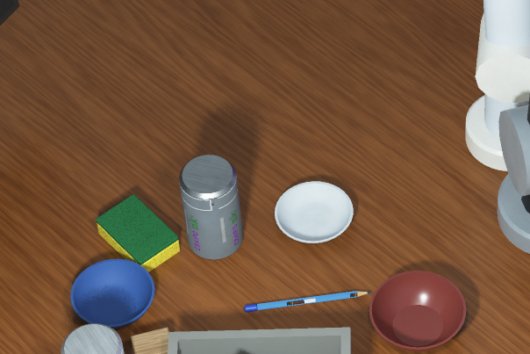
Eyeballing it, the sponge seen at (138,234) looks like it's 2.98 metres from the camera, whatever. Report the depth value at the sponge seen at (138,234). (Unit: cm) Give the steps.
Real size ≈ 6.2 cm
Edge pixels: (119, 253), (156, 215)
Size in pixels = sqrt((156 - 119)^2 + (253 - 215)^2) = 53 px
Focal length ≈ 2080 px
Distance from the camera = focal length * real size / size in pixels = 2080 * 6.2 / 53 = 243.3 cm
